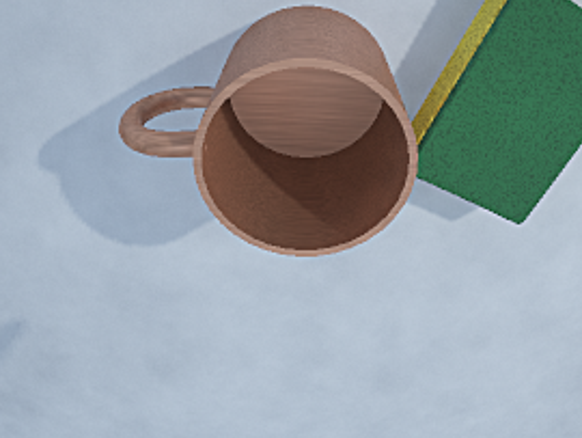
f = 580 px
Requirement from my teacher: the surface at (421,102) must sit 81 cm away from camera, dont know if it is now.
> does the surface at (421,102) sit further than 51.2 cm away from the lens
No
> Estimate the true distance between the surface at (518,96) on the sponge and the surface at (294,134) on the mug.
About 10.7 cm
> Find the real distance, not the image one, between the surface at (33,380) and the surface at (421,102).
About 33.4 cm
